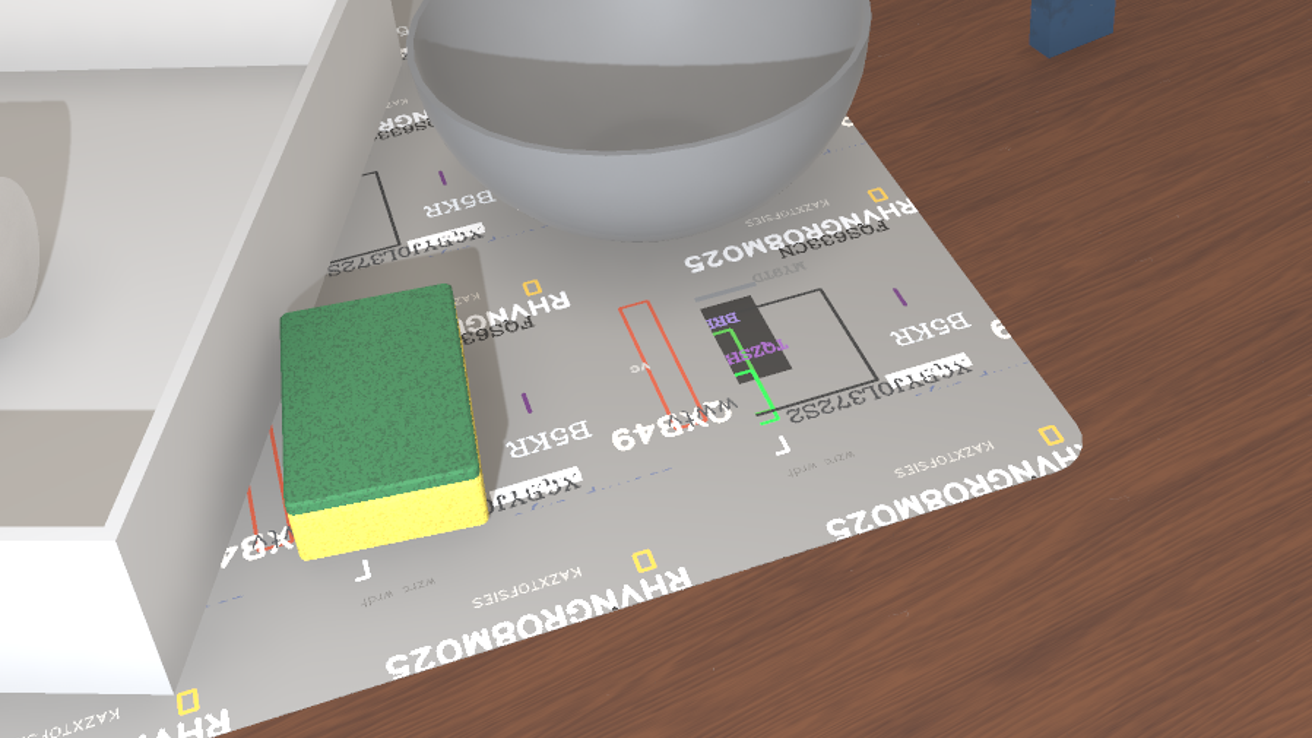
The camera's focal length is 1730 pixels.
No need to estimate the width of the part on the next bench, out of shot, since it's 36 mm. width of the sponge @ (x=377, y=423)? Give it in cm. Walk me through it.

Depth ≈ 62.8 cm
Endpoints: (282, 439), (470, 403)
Size in pixels = sqrt((470 - 282)^2 + (439 - 403)^2) = 191 px
True size = depth * size in pixels / focal length = 62.8 * 191 / 1730 = 6.9 cm
